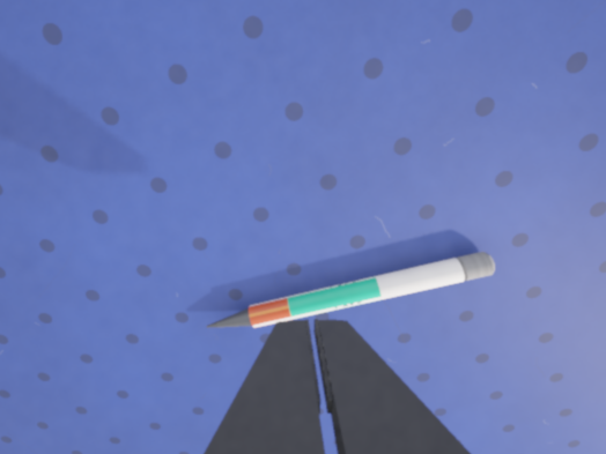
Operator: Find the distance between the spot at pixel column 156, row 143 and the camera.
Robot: ~9.9 cm
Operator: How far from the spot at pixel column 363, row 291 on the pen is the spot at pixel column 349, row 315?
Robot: ~1.8 cm
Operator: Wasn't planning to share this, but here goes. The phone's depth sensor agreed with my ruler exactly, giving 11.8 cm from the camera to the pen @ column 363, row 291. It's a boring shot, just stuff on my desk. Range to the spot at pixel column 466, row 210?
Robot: ~11.5 cm
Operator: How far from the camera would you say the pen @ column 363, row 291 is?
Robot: 11.8 cm
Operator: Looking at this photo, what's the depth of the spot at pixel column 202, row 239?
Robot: ~11.4 cm
